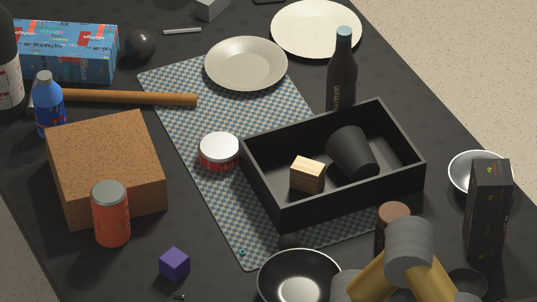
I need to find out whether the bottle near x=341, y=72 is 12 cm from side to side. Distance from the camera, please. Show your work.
Physical span ≈ 5.9 cm
Edge pixels: (327, 68), (357, 69)
Span in pixels = √((357 − 327)² + (69 − 68)²) = 30 px
Focal length ≈ 1440 px
Distance = focal length × physical span / span in pixels = 1440 × 5.9 / 30 = 283.2 cm
